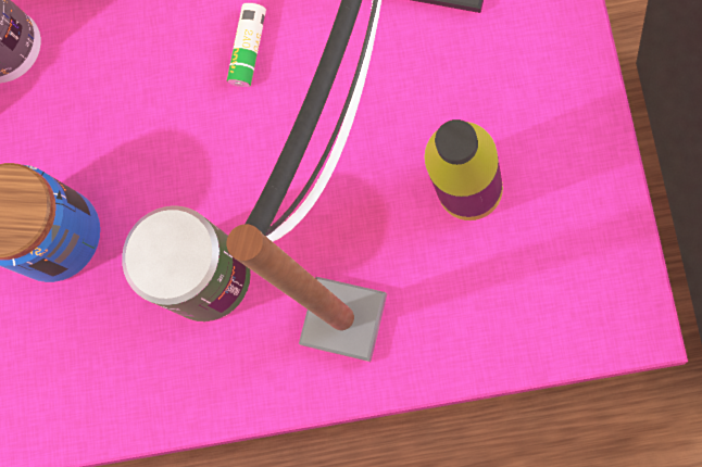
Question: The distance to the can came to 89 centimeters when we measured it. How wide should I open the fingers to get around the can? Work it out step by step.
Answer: Depth ≈ 89.0 cm (from the question)
Endpoints: (165, 308), (209, 220)
Size in pixels = √((209 − 165)² + (308 − 220)²) = 98 px
Focal length ≈ 1250 px
Actual size = depth × size in pixels / focal length = 89.0 × 98 / 1250 = 7.0 cm
